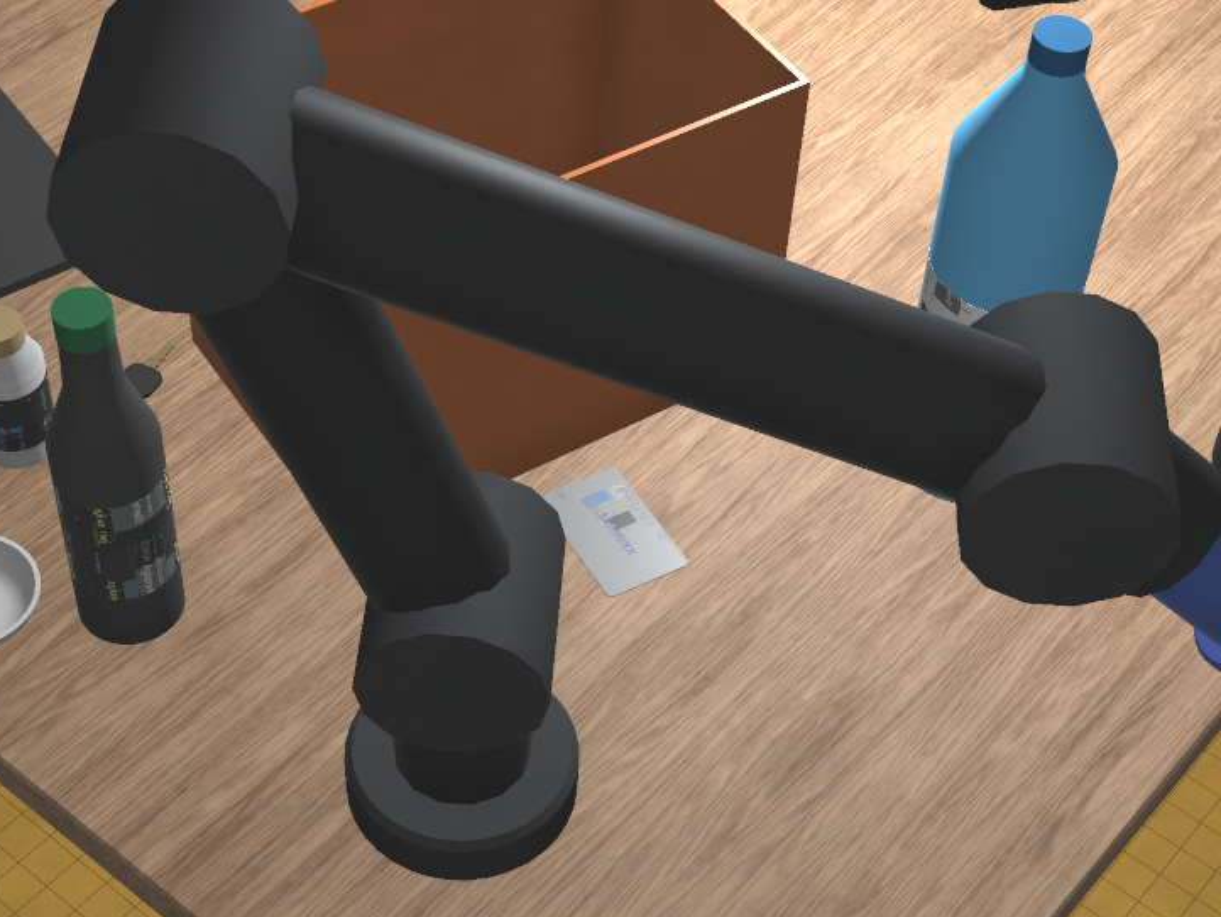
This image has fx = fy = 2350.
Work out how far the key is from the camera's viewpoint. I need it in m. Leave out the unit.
1.44
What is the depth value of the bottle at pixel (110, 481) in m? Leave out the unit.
1.2
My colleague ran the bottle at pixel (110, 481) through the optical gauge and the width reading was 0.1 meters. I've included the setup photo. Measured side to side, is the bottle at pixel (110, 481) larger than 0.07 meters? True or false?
True.
